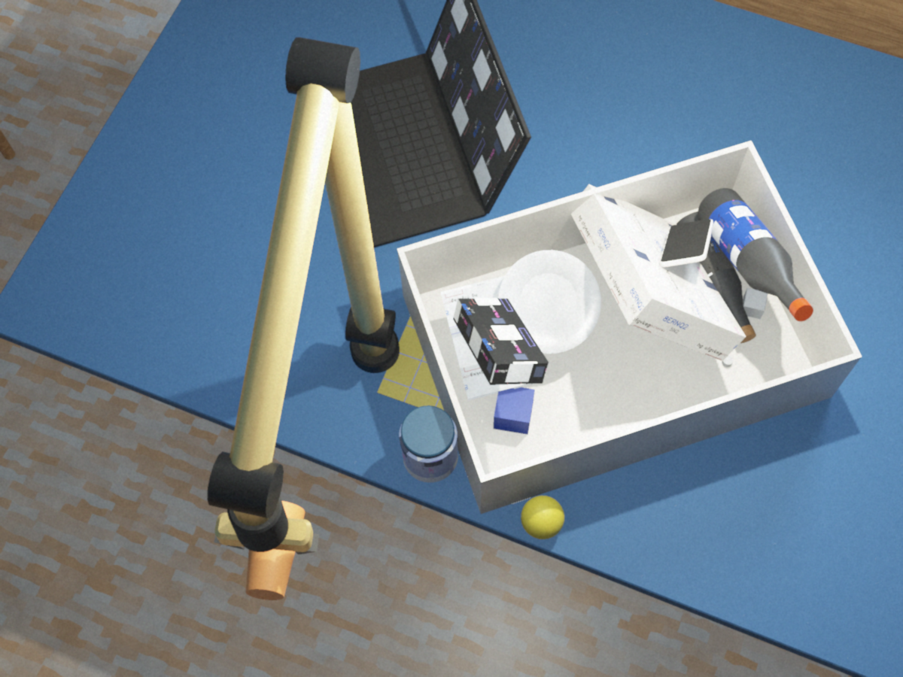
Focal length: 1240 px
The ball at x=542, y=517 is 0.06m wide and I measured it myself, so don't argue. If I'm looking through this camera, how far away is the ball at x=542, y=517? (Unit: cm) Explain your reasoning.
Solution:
Real size ≈ 6.0 cm (given)
Endpoints: (521, 517), (563, 517)
Size in the image = 563 - 521 = 42 px
Depth = focal length × real size / size in the image = 1240 × 6.0 / 42 = 177.1 cm
